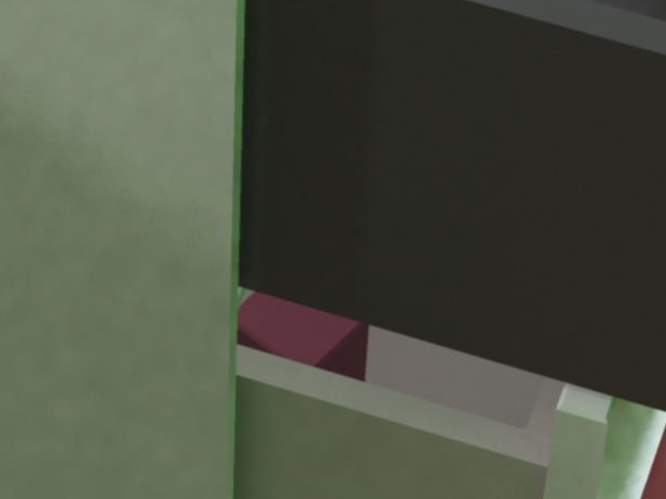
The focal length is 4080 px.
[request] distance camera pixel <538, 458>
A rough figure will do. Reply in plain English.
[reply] In camera coordinates, pixel <538, 458> has a depth of 93 cm.
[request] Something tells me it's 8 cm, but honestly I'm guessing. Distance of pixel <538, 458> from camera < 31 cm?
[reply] No.
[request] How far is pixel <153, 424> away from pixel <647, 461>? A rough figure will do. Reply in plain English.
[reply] Straight-line distance, pixel <153, 424> to pixel <647, 461>: 16 cm.
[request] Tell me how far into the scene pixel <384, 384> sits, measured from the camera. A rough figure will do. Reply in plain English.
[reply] The camera is separated from pixel <384, 384> by 108 cm.
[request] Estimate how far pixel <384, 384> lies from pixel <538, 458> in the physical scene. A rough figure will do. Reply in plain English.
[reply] A string stretched from pixel <538, 458> to pixel <384, 384> would measure 16 cm.
